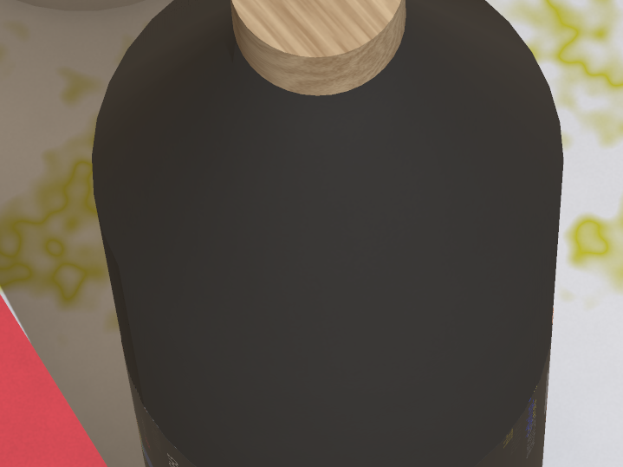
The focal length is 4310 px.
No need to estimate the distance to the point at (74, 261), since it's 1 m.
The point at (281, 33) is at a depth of 0.694 m.
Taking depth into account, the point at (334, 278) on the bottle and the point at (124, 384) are 0.258 m apart.
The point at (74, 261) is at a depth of 1 m.
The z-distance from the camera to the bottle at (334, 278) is 0.736 m.
